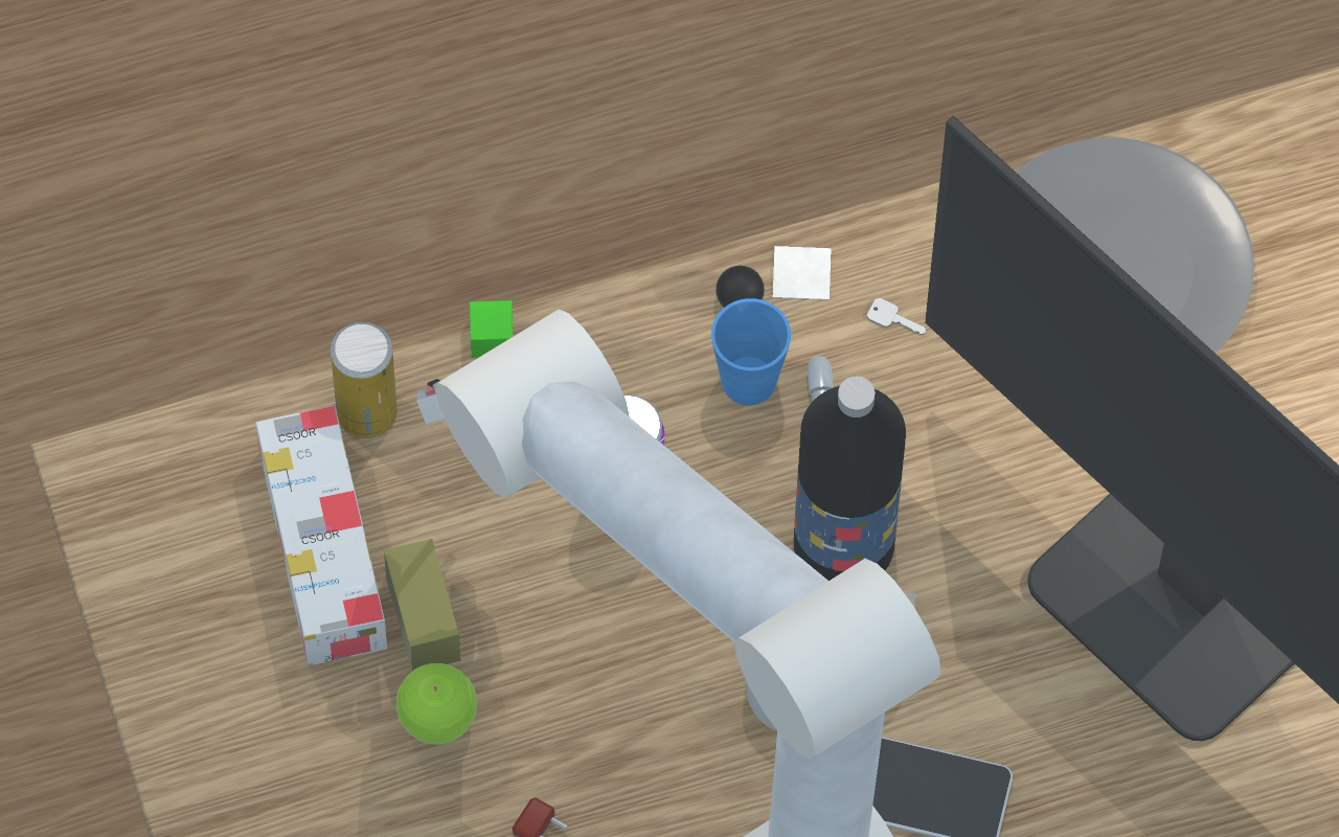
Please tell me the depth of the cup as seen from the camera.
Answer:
5.47m.
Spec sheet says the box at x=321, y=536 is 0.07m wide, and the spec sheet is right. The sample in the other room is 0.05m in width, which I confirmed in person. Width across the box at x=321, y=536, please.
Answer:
0.07m.
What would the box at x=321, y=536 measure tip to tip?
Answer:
0.21m.
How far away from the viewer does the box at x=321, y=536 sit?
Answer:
5.23m.
